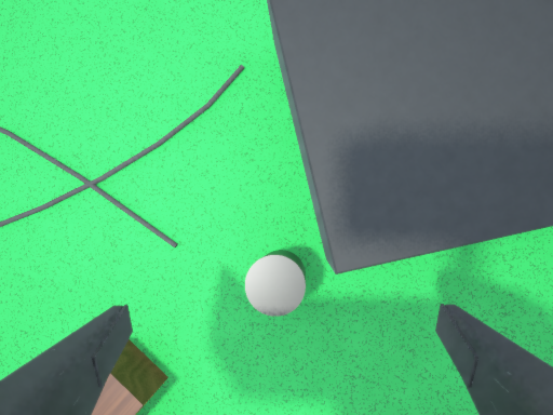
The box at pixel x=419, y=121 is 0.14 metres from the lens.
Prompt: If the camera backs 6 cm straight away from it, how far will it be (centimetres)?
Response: It works out to 20 cm.

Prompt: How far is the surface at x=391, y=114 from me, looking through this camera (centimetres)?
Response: It's 14.1 cm away.

